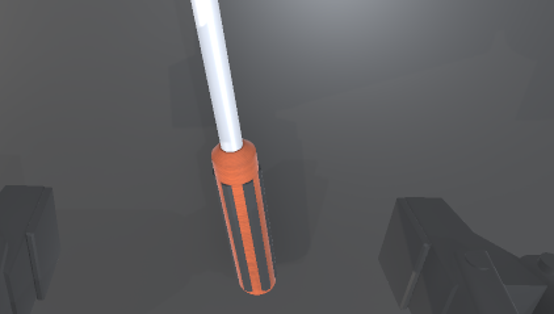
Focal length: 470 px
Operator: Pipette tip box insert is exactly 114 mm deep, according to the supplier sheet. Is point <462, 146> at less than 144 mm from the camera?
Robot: No
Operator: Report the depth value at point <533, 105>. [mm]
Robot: Point <533, 105> sits 166 mm from the camera.
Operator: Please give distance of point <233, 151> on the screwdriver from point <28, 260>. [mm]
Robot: Taking depth into account, point <233, 151> on the screwdriver and point <28, 260> are 64 mm apart.
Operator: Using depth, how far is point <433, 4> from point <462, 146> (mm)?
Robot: As the crow flies, point <433, 4> to point <462, 146> is 55 mm.
